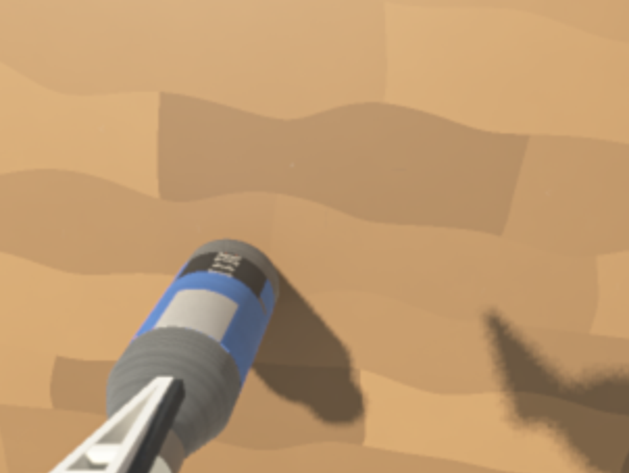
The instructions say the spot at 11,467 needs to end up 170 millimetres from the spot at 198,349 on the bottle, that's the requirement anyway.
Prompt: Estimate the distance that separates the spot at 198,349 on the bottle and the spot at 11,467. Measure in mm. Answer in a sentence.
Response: A string stretched from the spot at 198,349 on the bottle to the spot at 11,467 would measure 233 millimetres.

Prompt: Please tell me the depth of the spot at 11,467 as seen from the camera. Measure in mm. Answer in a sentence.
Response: The spot at 11,467 has a depth from the camera of 452 millimetres.

